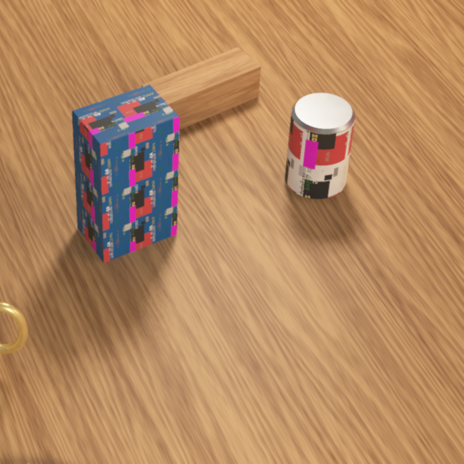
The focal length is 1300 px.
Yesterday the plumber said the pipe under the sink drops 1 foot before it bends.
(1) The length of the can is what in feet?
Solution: 0.4
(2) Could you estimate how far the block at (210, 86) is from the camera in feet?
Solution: 5.4
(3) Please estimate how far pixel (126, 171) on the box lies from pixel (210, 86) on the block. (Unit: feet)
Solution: 0.9
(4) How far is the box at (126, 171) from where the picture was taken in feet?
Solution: 4.6
